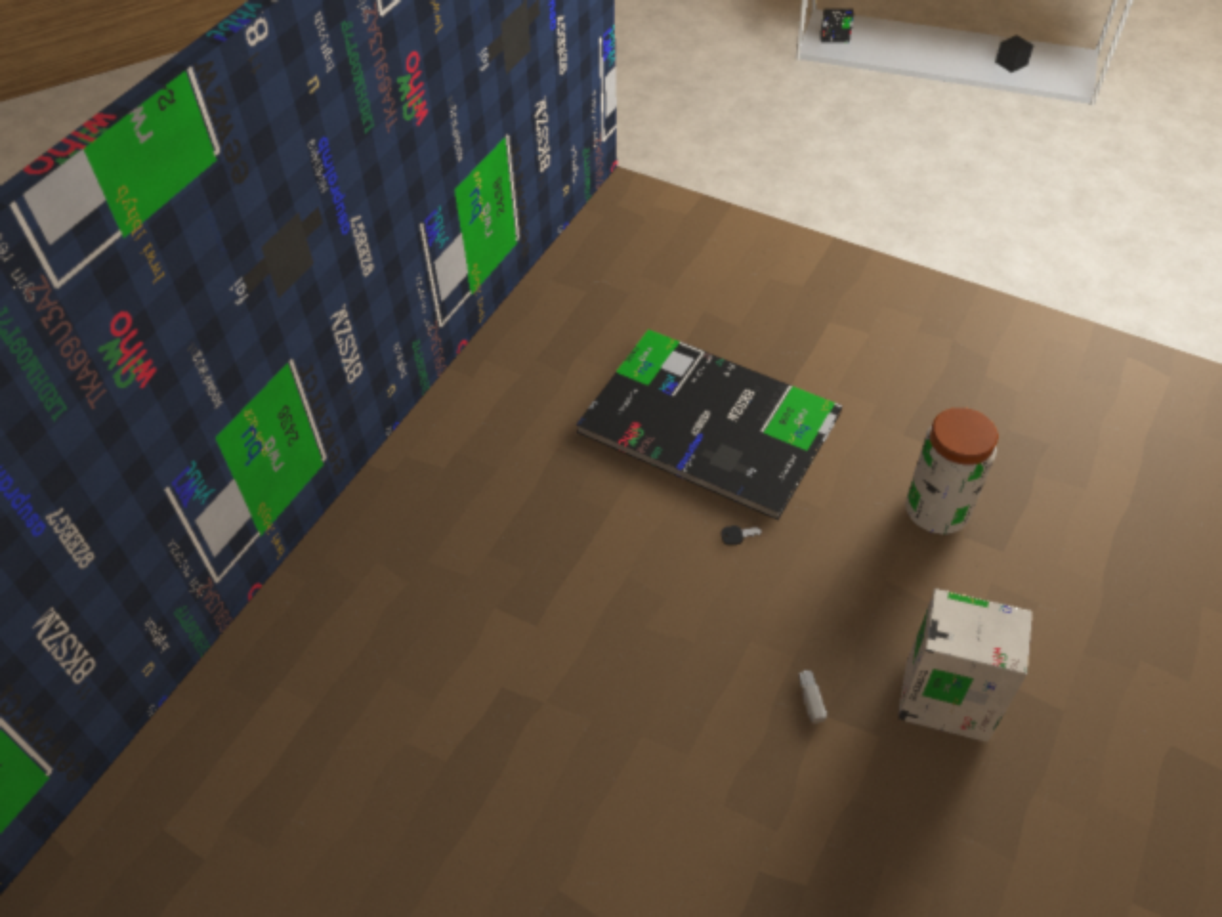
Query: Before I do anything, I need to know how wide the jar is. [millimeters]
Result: 63
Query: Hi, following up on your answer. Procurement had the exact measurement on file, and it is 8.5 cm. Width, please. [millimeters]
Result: 85
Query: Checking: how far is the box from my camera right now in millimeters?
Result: 1254
